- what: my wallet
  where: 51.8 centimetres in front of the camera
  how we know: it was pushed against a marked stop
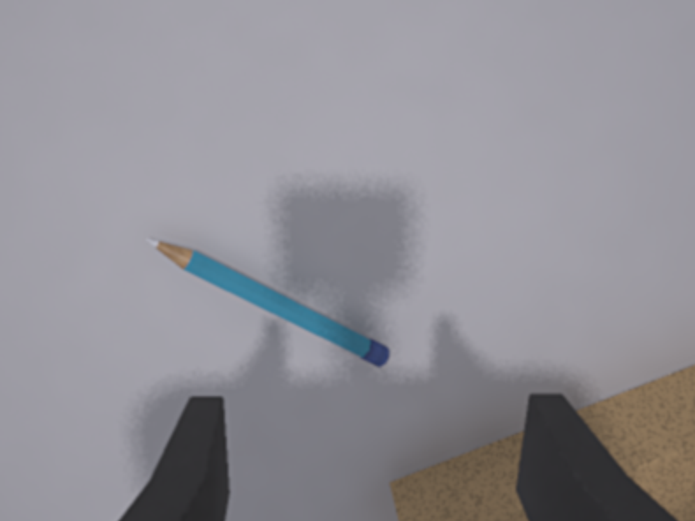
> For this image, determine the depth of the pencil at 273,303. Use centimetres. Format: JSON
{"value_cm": 19.6}
